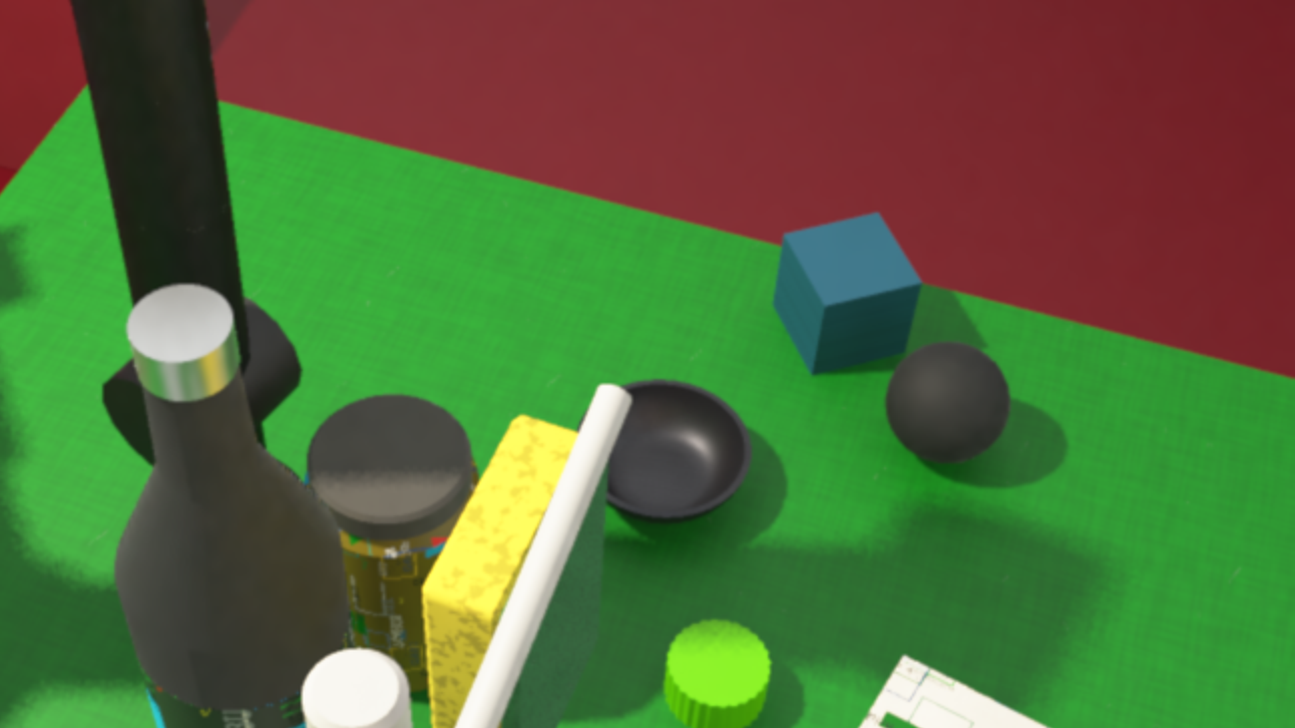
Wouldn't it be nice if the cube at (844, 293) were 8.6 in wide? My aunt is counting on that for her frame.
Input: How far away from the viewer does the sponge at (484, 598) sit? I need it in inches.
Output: 19.8
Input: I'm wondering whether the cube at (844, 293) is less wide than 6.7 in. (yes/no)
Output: Yes
